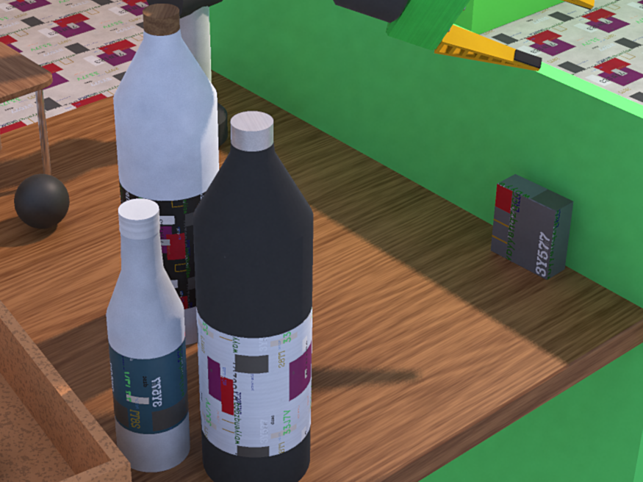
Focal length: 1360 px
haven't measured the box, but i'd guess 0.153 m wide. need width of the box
I'd say 0.077 m.
